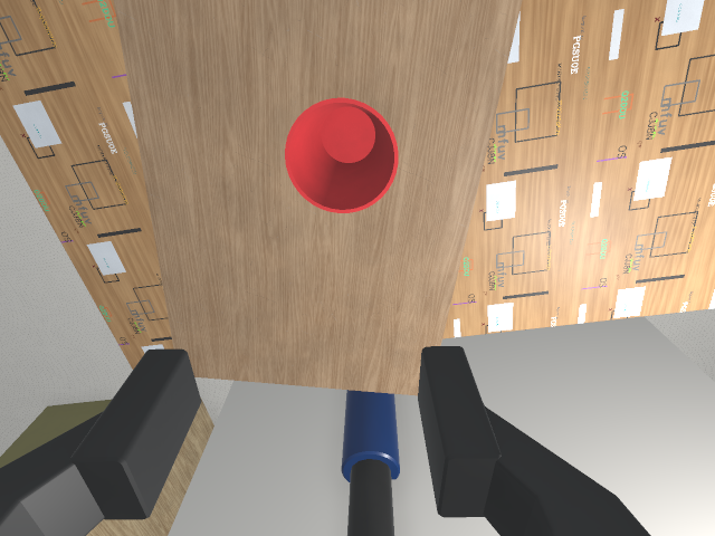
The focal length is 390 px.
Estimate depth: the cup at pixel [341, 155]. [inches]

15.4 inches

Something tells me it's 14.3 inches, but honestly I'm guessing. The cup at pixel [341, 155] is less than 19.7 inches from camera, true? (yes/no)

yes

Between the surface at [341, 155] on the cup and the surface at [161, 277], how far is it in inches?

10.3 inches

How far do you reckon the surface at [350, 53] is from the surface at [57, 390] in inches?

84.5 inches

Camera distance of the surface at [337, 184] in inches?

13.7 inches

